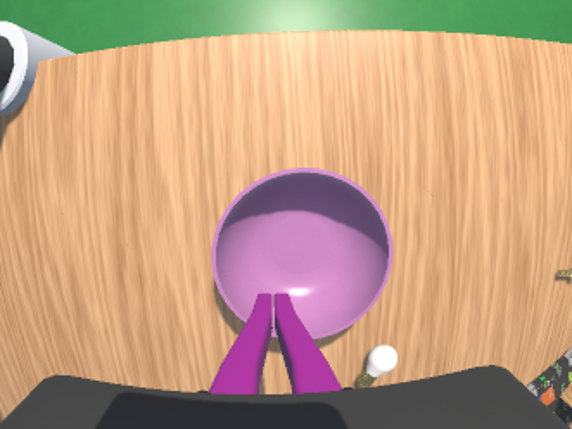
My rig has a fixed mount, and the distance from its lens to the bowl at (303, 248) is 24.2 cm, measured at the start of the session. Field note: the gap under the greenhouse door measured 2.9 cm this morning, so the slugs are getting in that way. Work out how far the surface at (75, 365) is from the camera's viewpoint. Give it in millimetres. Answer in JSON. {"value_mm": 259}
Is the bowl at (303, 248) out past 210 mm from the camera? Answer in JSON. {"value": true}
